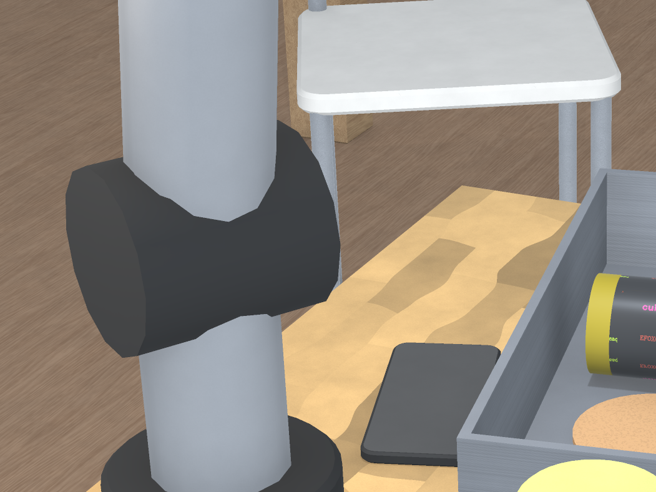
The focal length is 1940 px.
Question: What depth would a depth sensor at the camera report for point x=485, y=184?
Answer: I'd estimate 349.4 cm.

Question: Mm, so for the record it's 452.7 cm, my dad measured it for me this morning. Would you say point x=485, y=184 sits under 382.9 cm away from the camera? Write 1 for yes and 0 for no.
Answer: 0

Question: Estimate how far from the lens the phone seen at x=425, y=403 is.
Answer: 158.6 cm from the camera.

